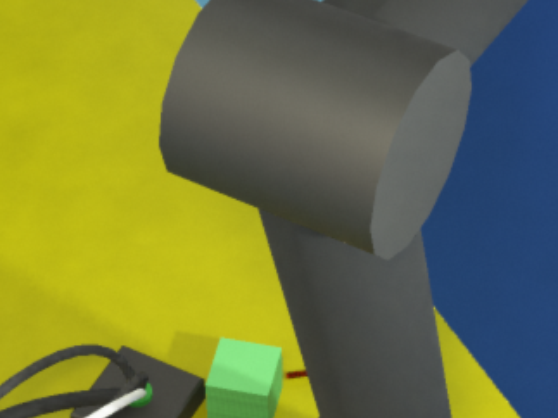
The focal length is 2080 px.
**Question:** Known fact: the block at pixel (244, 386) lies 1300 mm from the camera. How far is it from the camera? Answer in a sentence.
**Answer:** The camera sees the block at pixel (244, 386) at a depth of 1300 mm.

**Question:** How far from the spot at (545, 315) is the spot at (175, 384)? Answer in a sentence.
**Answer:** The vector from the spot at (175, 384) to the spot at (545, 315) has a length of 632 mm.

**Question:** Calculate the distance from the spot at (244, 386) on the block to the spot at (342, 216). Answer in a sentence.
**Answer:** A string stretched from the spot at (244, 386) on the block to the spot at (342, 216) would measure 531 mm.

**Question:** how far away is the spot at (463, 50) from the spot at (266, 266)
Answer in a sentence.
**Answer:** The distance from the spot at (266, 266) to the spot at (463, 50) is 556 mm.

